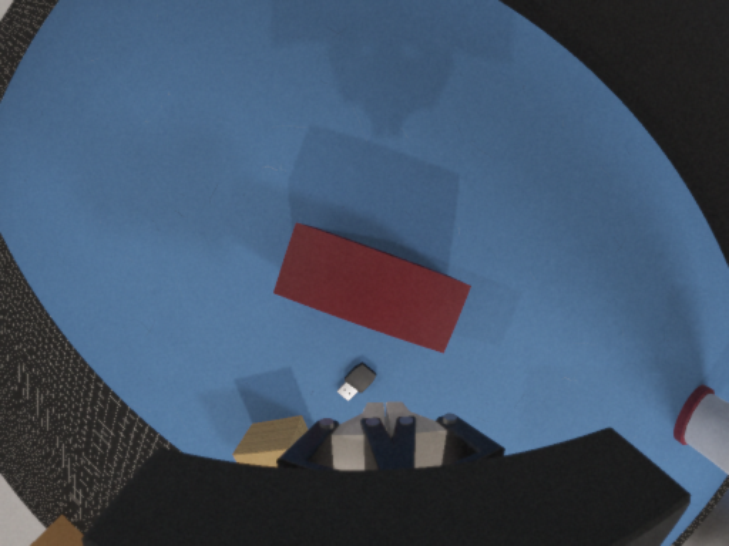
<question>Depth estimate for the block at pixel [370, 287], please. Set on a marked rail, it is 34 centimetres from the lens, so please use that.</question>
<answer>34 centimetres</answer>
